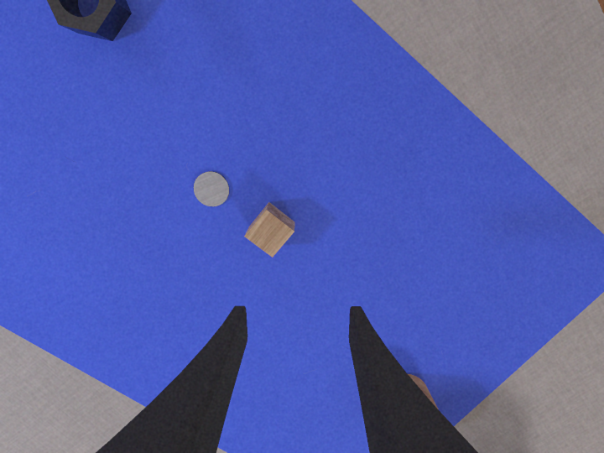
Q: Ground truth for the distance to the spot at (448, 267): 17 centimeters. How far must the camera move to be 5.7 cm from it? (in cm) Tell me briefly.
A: Going by the figure you gave, it's 11.3 cm.
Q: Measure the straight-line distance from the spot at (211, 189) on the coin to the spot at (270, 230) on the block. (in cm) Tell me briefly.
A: Straight line: 3.5 cm.
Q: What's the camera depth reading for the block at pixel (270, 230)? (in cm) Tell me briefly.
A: It's 14.7 cm away.
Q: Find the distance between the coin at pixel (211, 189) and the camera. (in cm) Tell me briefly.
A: The camera is 15.6 cm from the coin at pixel (211, 189).
